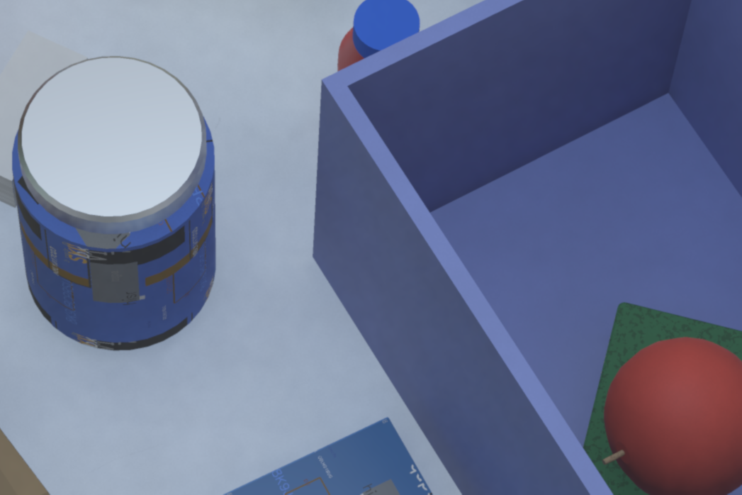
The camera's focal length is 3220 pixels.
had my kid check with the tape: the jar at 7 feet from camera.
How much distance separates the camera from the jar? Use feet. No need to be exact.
7 feet.
